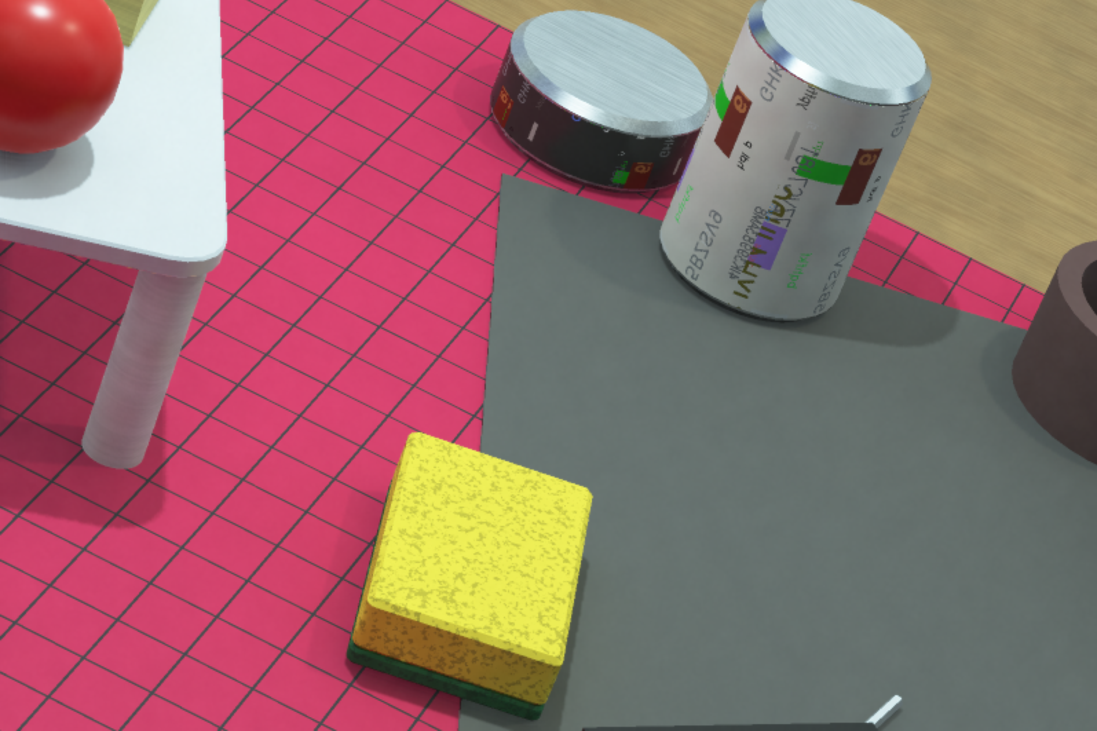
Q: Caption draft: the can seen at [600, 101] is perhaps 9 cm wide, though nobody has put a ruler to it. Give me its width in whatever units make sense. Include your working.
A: Depth ~ 163.2 cm
Endpoints: (503, 62), (696, 140)
Size in pixels = sqrt((696 - 503)**2 + (140 - 62)**2) = 208 px
Focal length ~ 4150 px
True size = depth * size in pixels / focal length = 163.2 * 208 / 4150 = 8.2 cm
